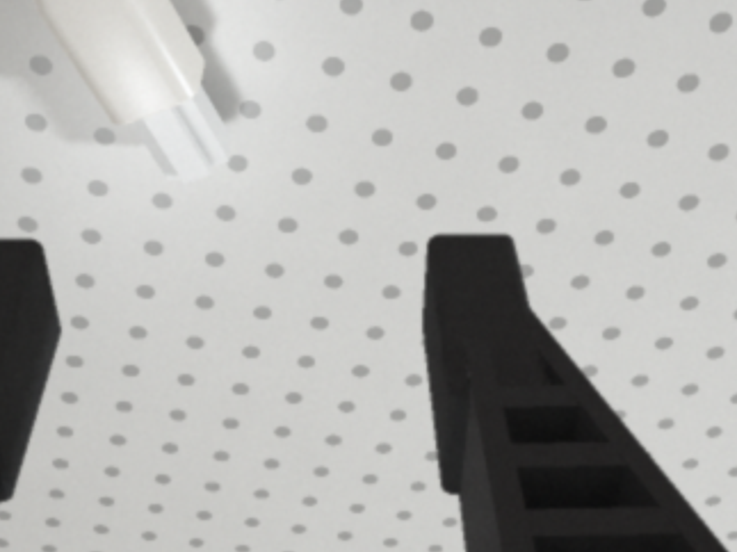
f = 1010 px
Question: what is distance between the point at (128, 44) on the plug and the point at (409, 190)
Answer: I'd say 61 millimeters.

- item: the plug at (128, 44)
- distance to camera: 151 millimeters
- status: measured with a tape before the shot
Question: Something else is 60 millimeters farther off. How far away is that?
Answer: It works out to 211 millimeters.

